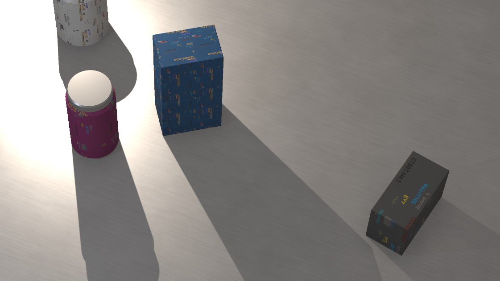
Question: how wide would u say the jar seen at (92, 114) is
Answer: About 0.07 meters across.

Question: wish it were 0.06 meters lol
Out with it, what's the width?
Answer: Looks like 0.07 meters.

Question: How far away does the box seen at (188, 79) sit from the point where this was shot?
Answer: The depth is 2.08 meters.

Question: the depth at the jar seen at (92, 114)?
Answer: Looks like 2.06 meters.

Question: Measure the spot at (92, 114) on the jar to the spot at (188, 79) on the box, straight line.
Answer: Roughly 0.15 meters in a straight line.

